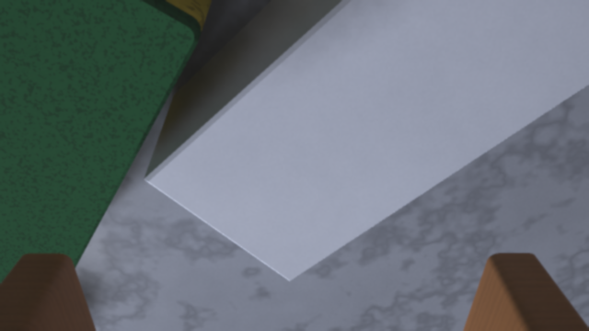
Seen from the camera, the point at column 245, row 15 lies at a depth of 14.2 centimetres.
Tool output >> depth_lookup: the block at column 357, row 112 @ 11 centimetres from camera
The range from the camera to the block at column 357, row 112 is 11 centimetres.
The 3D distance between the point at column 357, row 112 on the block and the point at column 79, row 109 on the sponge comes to 6.9 centimetres.
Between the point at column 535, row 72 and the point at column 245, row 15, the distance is 8.4 centimetres.
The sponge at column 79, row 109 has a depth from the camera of 11.8 centimetres.
